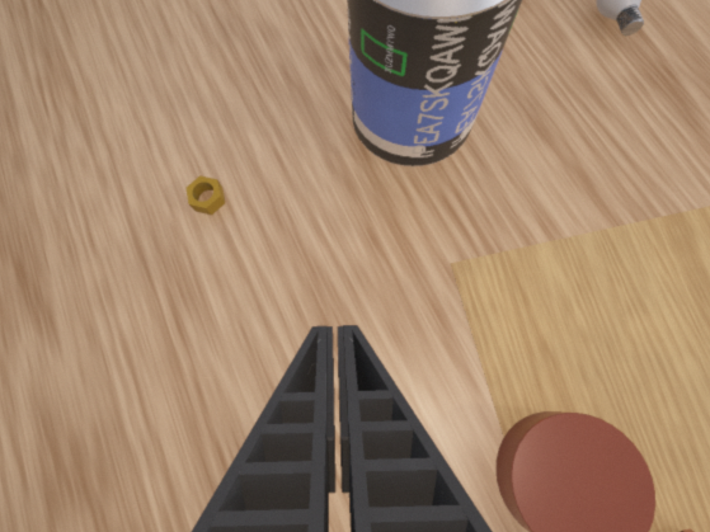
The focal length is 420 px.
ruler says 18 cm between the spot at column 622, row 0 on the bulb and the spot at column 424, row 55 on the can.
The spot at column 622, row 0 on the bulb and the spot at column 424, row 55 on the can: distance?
18 cm
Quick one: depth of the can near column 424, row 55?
around 17.2 cm
